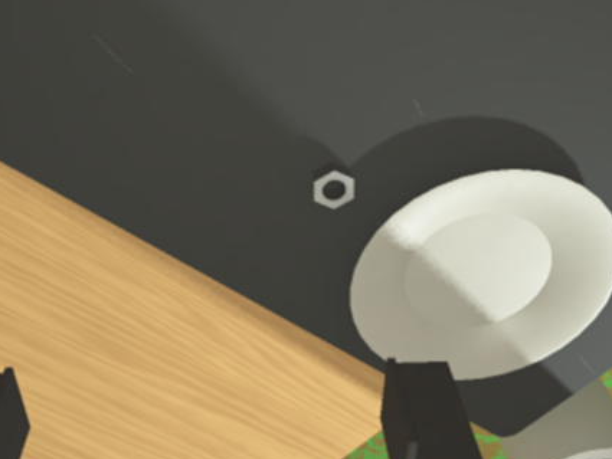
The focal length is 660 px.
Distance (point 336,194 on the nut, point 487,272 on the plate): 10 cm
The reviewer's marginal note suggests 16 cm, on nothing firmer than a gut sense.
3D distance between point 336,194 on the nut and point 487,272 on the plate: 10 cm
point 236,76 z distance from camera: 30 cm
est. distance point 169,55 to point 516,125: 17 cm
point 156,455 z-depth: 45 cm
